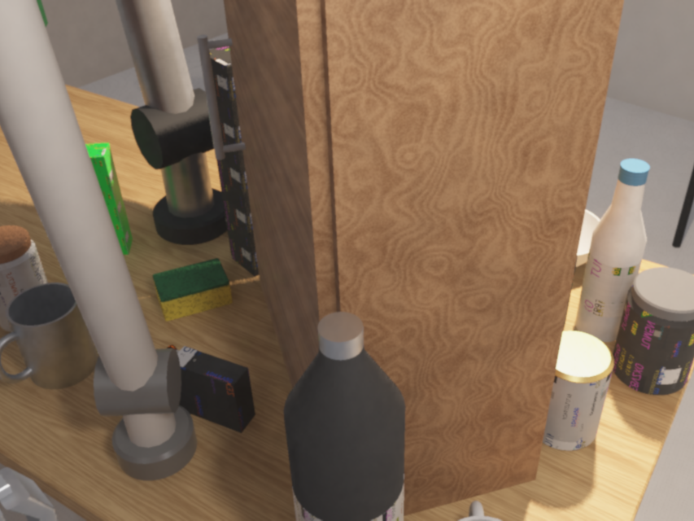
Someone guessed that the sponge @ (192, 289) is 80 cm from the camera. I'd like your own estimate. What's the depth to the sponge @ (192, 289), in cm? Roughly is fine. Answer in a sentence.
The sponge @ (192, 289) has a depth from the camera of 98 cm.

